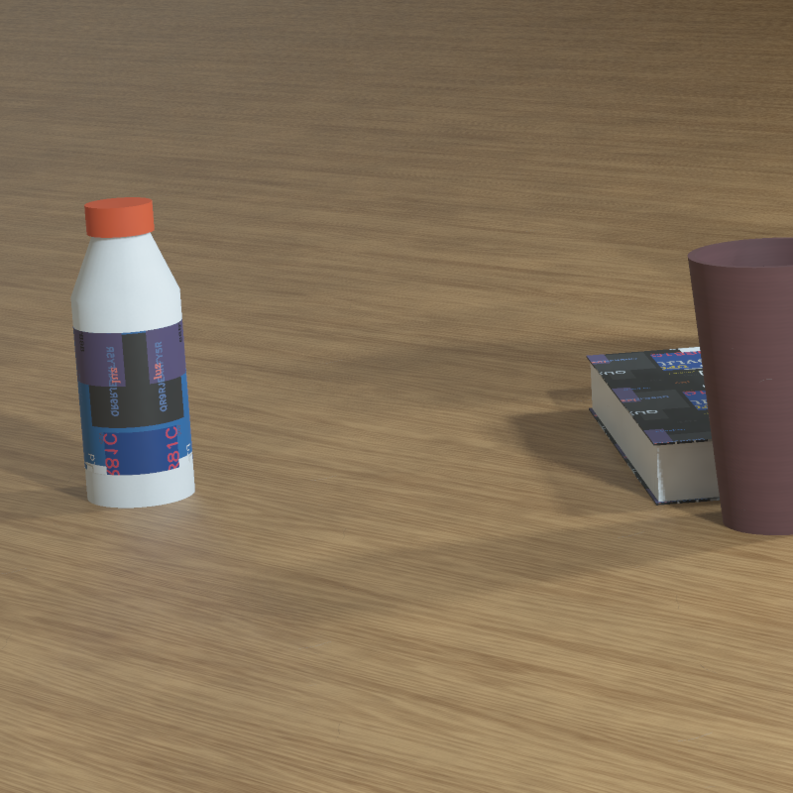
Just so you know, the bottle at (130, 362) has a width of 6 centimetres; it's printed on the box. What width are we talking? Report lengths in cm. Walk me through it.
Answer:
Actual size ≈ 6.0 cm (given)
No estimate is needed, so the answer is 6.0 cm.
